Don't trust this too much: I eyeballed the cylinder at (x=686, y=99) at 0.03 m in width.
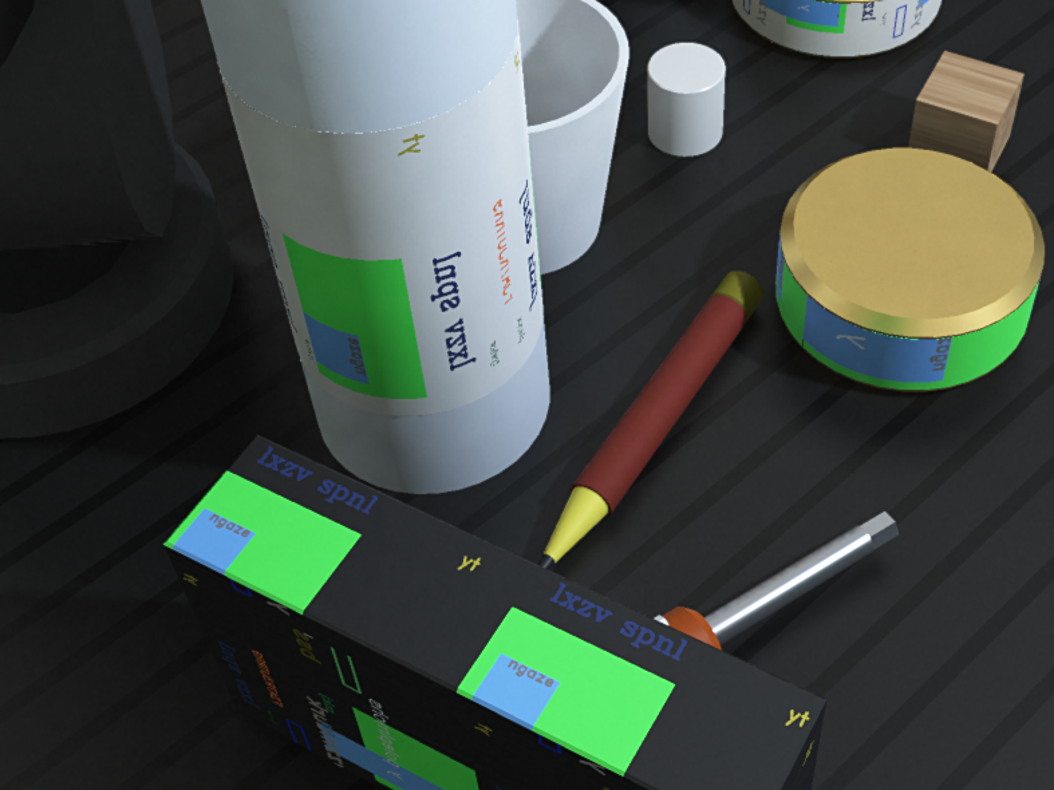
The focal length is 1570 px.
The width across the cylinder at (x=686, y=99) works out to 0.027 m.
